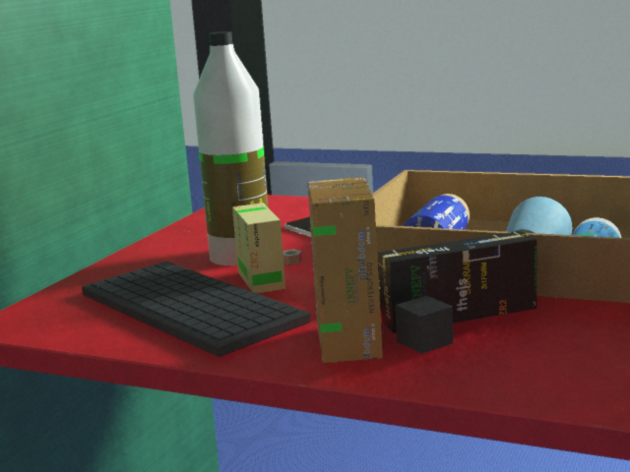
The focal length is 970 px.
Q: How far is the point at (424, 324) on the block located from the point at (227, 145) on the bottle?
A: 42.1 centimetres
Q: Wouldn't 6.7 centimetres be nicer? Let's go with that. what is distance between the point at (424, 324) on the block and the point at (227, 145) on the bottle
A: 42.1 centimetres
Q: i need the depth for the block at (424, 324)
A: 100.1 centimetres
